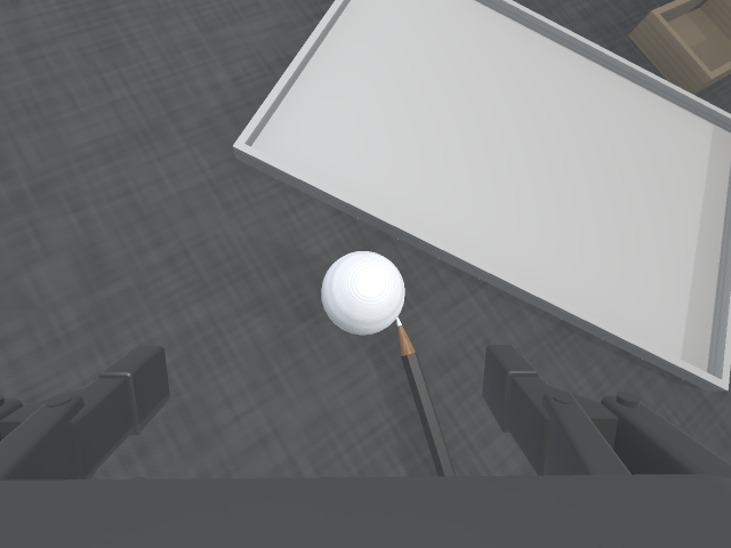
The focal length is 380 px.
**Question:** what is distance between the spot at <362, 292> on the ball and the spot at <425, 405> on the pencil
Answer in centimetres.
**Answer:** 6.9 cm.

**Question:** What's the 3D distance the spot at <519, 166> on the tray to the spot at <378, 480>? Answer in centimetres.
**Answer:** 24.9 cm.

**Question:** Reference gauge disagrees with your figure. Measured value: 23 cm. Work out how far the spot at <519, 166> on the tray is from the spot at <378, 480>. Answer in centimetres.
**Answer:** 23 cm.

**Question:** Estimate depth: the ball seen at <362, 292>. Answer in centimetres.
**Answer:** 15.5 cm.

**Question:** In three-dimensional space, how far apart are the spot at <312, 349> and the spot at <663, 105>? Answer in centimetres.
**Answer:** 29.4 cm.

